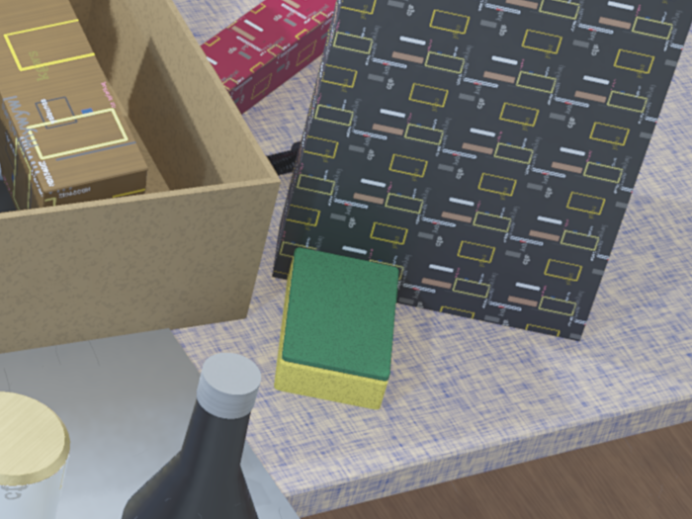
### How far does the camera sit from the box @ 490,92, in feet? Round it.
~6ft

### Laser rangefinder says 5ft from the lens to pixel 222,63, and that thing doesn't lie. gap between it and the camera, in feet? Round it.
5ft

